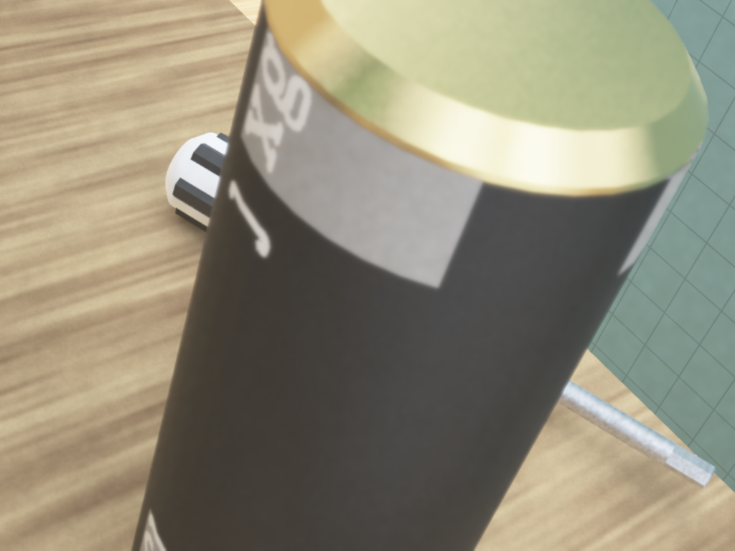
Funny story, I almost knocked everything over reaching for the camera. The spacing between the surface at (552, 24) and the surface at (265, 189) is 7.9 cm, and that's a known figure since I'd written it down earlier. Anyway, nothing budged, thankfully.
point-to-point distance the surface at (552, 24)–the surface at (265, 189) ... 7.9 cm
